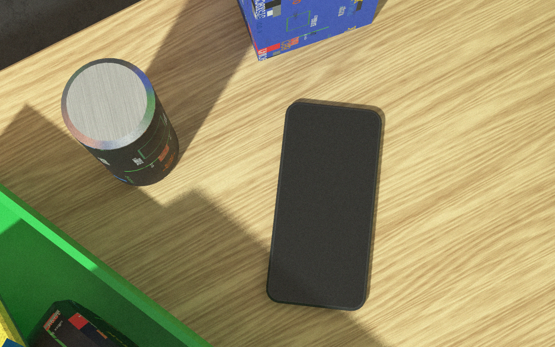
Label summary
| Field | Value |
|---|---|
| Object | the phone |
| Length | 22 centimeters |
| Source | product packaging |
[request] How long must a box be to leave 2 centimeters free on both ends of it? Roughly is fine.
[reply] 26 centimeters
